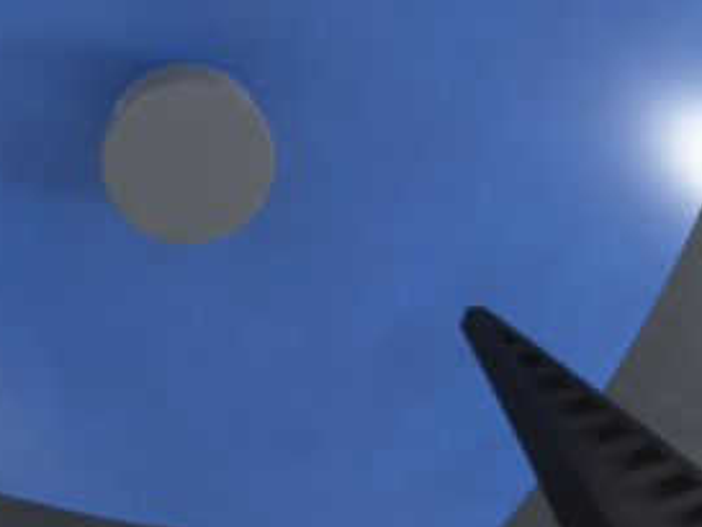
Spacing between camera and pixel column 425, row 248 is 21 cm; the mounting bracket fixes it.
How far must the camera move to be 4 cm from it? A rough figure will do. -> That comes to 17 cm.
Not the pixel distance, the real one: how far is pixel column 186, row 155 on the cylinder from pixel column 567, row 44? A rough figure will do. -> It comes to 13 cm.
